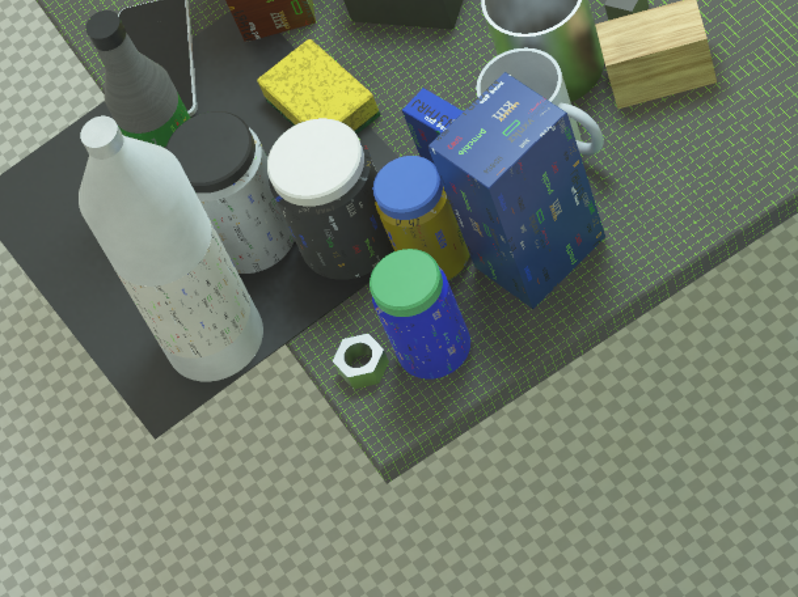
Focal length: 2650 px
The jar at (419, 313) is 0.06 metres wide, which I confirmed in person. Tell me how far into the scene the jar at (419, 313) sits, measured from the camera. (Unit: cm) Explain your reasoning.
Real size: about 6.0 cm (given)
Endpoints: (384, 328), (453, 299)
Size in pixels = sqrt((453 - 384)^2 + (328 - 299)^2) = 75 px
Distance from the camera = focal length * real size / size in pixels = 2650 * 6.0 / 75 = 212.0 cm
